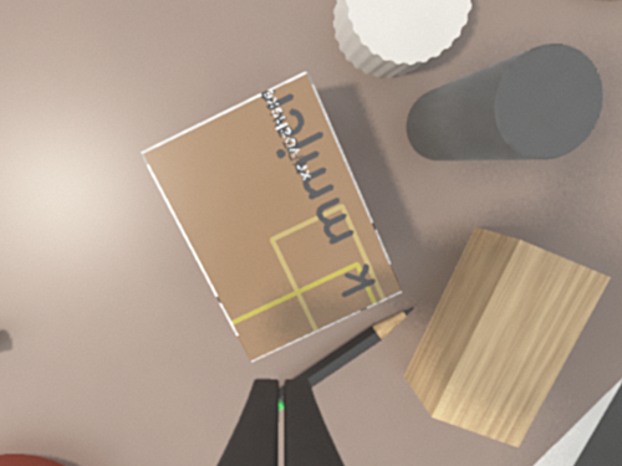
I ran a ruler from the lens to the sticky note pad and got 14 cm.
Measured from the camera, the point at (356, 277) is 18.2 cm away.
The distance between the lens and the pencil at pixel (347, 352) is 23.8 cm.
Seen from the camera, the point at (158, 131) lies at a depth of 22 cm.
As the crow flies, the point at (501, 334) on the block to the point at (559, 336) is 2.7 cm.
